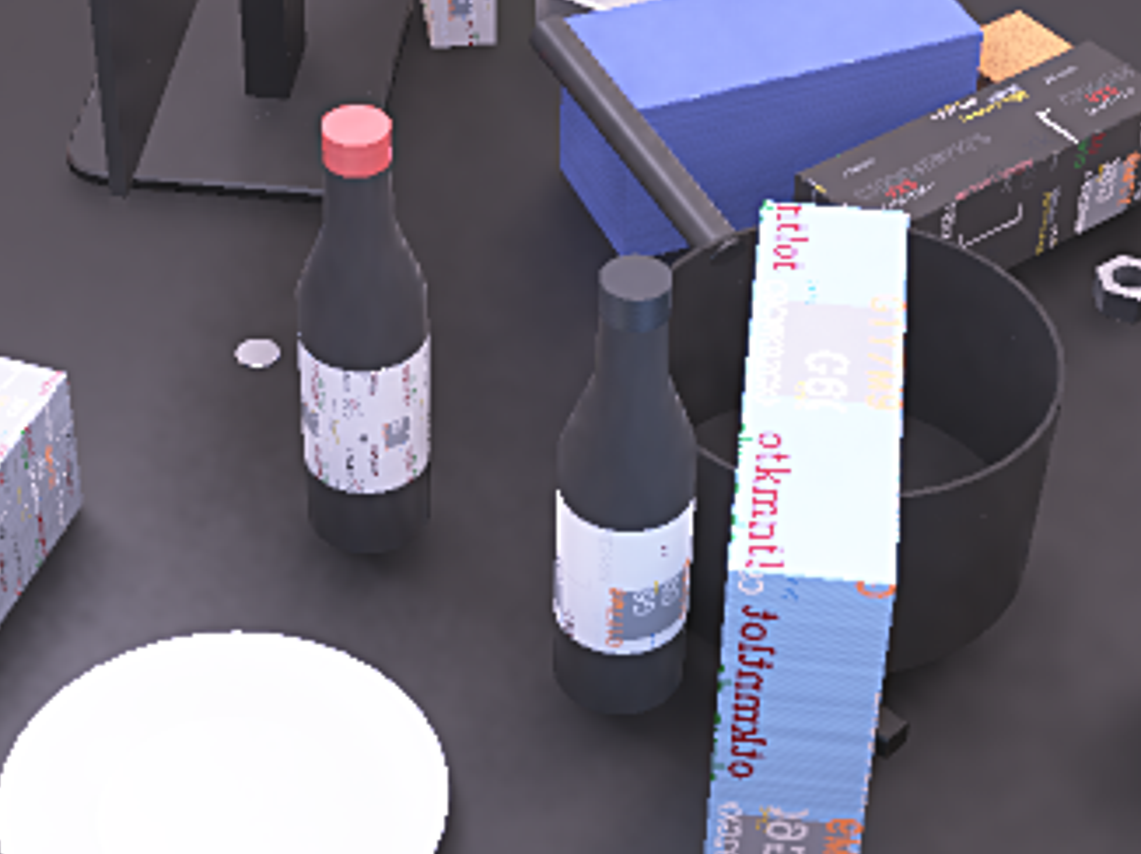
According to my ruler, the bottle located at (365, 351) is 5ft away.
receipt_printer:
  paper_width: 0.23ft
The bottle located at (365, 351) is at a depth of 5ft.
